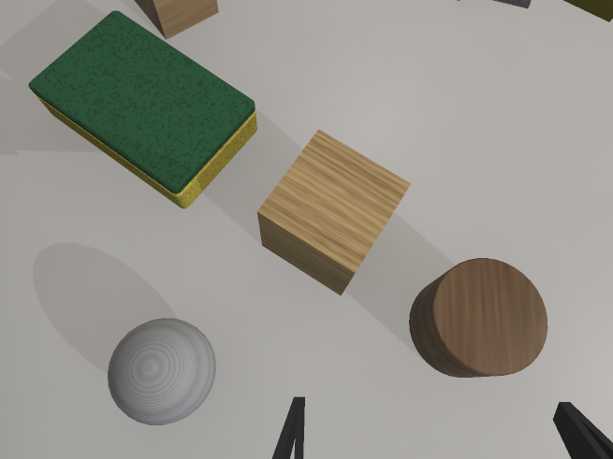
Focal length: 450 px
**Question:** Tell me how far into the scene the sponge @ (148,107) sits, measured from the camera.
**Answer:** About 8.3 inches

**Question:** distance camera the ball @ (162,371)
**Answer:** About 6.3 inches

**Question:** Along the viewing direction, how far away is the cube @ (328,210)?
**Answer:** About 7 inches

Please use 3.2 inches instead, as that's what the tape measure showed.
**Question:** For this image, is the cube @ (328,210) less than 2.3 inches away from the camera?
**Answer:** No

